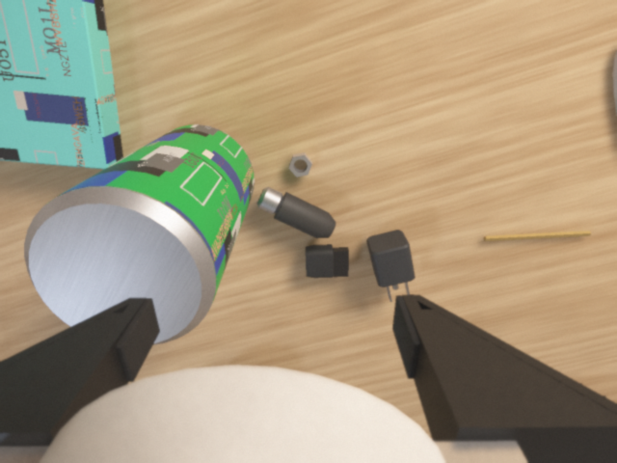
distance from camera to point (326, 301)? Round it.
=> 28 cm.
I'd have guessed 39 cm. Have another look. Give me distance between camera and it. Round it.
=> 28 cm.
